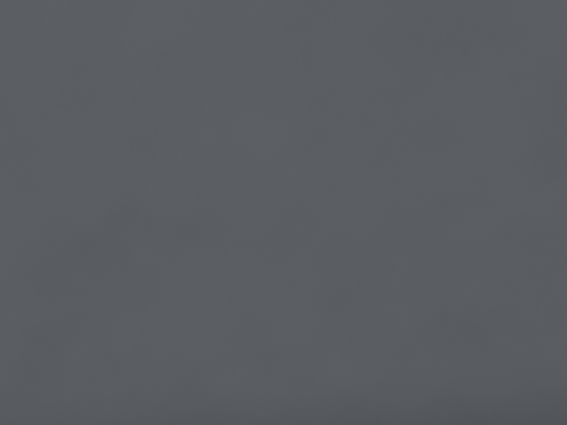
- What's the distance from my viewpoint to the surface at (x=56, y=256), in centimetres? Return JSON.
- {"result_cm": 72.5}
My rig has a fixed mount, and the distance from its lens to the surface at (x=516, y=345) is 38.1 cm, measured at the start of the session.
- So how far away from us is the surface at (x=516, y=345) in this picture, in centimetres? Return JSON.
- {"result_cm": 38.1}
